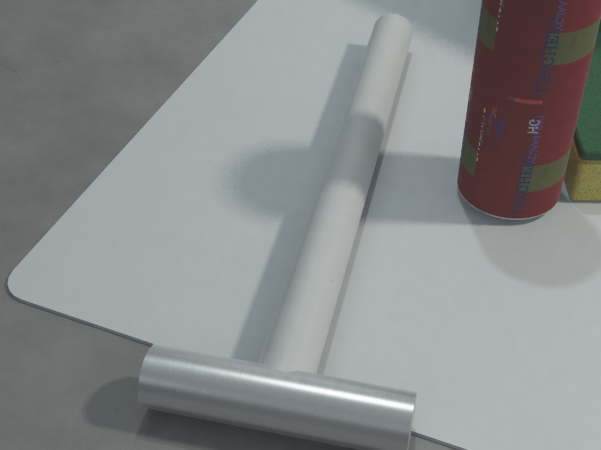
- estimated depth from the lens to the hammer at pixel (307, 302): 42.6 centimeters
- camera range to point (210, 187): 52.4 centimeters
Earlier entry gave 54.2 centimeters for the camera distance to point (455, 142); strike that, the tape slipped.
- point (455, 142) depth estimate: 55.3 centimeters
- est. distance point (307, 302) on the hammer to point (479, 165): 12.2 centimeters
